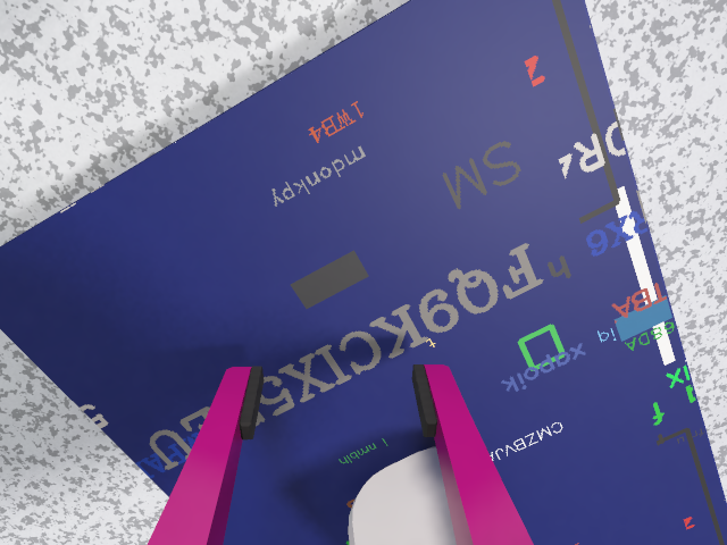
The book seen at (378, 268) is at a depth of 11.2 cm.
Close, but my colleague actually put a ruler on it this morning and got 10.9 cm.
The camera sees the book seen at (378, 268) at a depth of 10.9 cm.
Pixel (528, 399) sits 12.9 cm from the camera.
